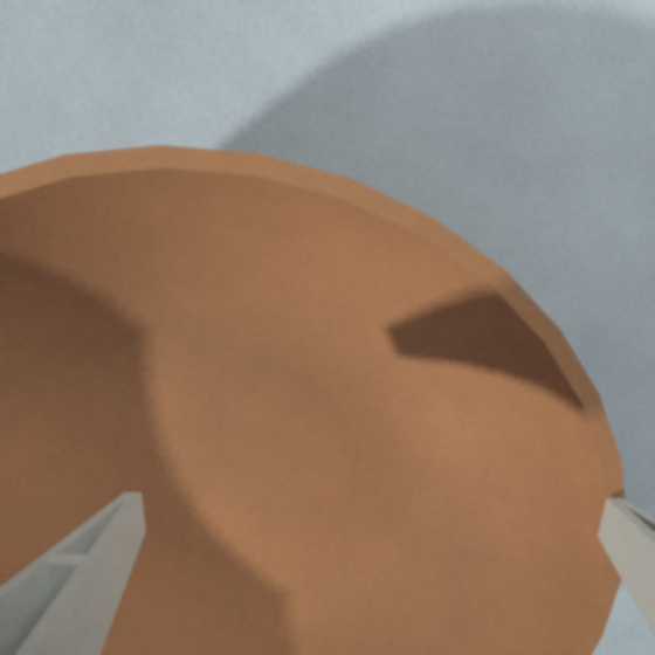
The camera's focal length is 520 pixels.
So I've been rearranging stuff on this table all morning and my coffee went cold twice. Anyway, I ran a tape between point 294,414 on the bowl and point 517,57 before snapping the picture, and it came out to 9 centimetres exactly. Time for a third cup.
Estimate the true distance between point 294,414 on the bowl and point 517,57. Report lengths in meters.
0.09
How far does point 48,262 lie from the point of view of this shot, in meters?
0.095
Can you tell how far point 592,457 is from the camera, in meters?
0.089
